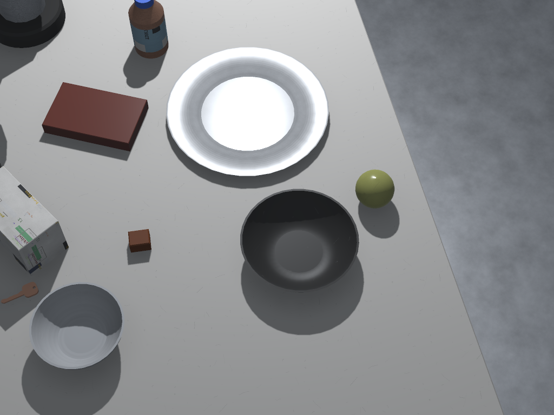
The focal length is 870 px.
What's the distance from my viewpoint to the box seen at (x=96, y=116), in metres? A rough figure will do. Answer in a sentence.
I'd say 1.3 metres.
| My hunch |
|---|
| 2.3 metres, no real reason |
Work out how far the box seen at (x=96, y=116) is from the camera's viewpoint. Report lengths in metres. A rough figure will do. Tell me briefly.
Approximately 1.3 metres.
